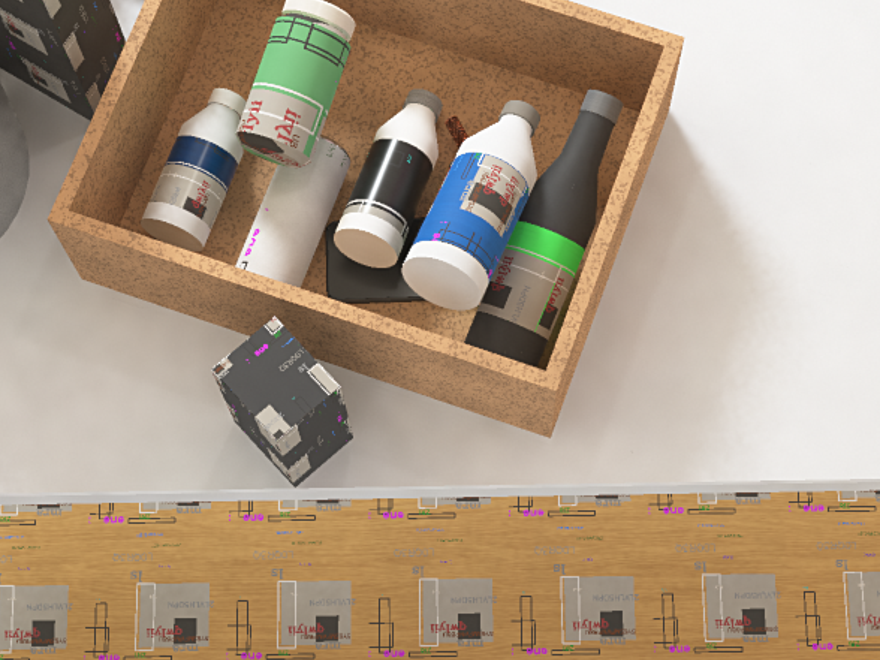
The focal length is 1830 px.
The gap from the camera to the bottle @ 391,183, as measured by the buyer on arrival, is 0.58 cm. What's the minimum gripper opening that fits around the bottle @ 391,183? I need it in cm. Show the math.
0.58 cm can't be right, so I'll go by the picture.
Depth ≈ 143.8 cm
Opposite edges: (364, 165), (423, 188)
Apparent size = √((423 - 364)² + (188 - 165)²) = 63 px
Actual size = depth × apparent size / focal length = 143.8 × 63 / 1830 = 5.0 cm
